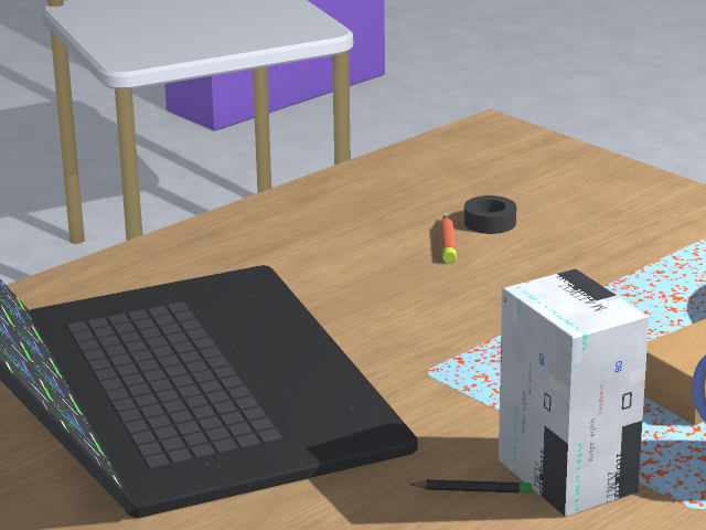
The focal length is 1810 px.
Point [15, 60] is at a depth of 4.3 m.
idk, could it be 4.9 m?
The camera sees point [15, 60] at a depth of 4.3 m.
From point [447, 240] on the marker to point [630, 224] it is 0.2 m.
